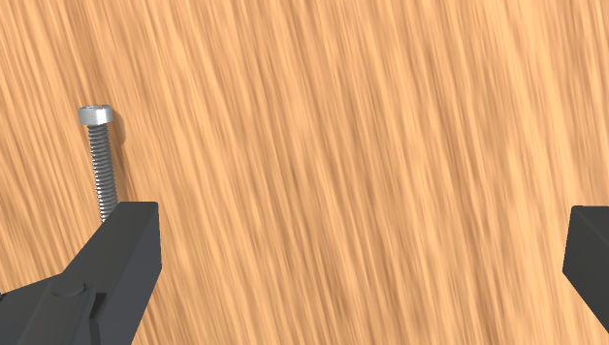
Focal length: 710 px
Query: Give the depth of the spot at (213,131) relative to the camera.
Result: approximately 0.277 meters
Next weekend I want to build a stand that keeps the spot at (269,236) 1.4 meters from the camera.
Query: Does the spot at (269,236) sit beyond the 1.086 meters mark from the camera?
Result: no
